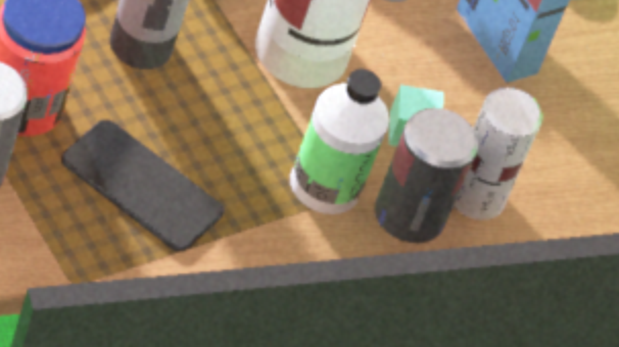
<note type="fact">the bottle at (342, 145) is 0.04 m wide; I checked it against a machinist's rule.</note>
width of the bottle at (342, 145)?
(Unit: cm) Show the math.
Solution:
Real size = 4.0 cm (from the question)
No estimate is needed, so the answer is 4.0 cm.
